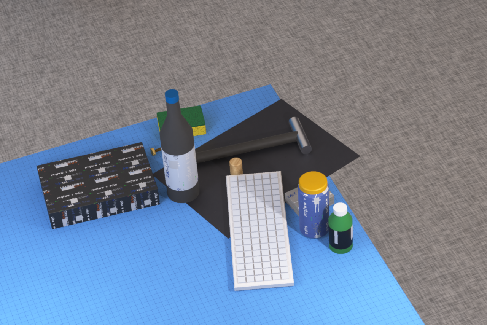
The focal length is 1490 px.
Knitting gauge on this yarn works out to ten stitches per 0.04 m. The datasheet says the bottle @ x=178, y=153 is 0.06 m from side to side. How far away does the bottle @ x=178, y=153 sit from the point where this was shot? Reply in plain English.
The depth of the bottle @ x=178, y=153 is 2.72 m.
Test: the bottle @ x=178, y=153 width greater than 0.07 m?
No
